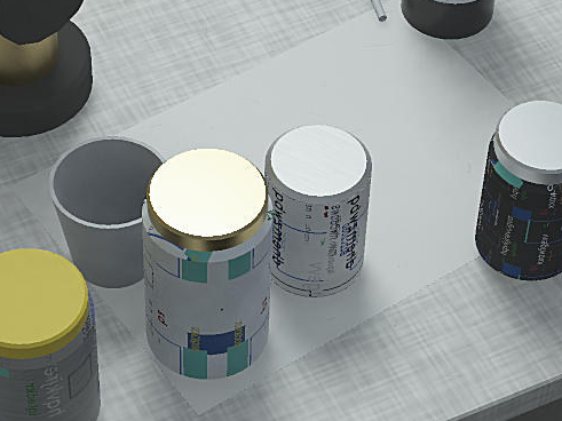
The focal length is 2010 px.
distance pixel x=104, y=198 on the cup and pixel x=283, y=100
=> 0.19 m
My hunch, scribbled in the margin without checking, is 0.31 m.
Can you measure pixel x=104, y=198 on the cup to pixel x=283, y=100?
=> 0.19 m
